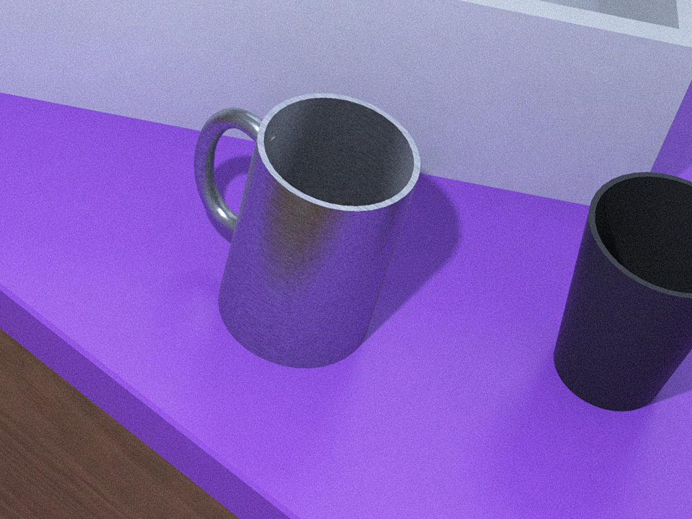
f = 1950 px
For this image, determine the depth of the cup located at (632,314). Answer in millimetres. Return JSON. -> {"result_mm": 905}
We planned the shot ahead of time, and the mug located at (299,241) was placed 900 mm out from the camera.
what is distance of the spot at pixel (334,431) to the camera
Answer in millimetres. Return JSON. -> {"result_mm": 940}
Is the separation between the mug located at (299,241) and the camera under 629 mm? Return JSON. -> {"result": false}
